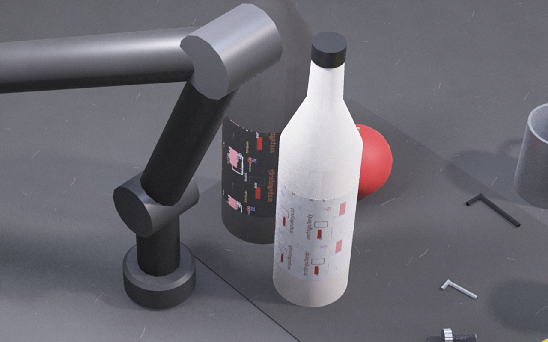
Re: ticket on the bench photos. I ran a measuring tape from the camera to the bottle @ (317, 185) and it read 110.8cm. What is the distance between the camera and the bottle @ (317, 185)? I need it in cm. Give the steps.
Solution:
Distance ≈ 110.8 cm (from the question)
There's nothing to calculate: the depth is 110.8 cm.
